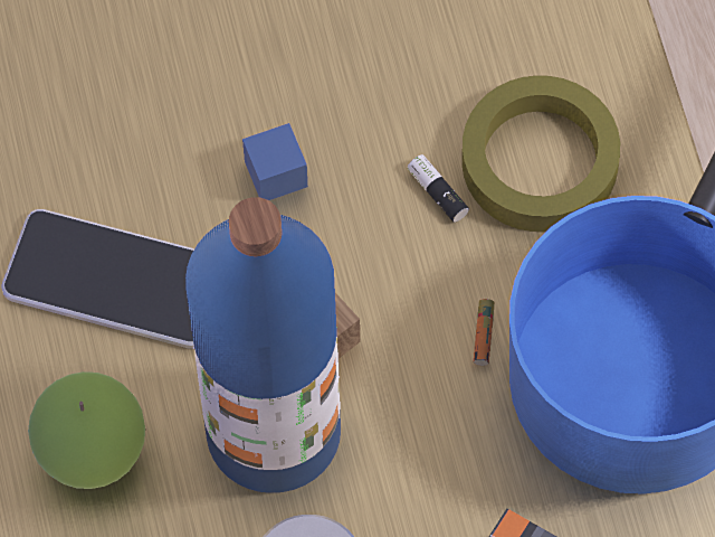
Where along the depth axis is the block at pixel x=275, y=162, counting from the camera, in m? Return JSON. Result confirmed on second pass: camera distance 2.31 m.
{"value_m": 2.31}
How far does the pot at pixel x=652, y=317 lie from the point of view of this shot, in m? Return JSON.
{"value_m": 2.29}
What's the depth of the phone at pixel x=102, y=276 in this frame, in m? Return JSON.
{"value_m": 2.3}
